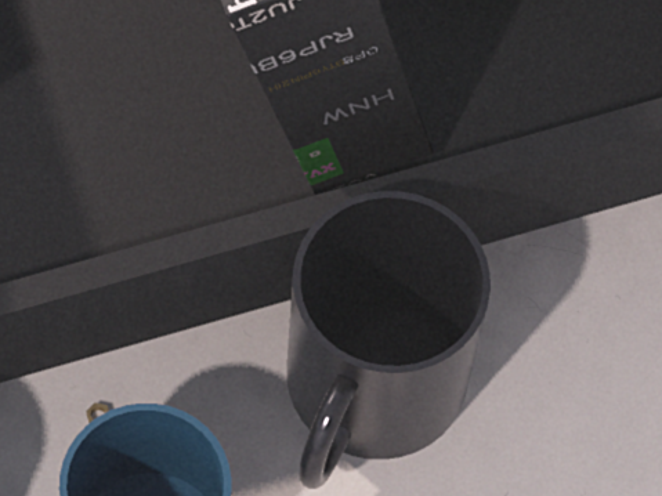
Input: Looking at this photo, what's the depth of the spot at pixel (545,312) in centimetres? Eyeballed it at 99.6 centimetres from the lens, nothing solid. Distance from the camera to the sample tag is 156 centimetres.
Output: ~118.1 centimetres.
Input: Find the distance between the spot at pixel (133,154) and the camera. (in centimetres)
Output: ~120.1 centimetres.
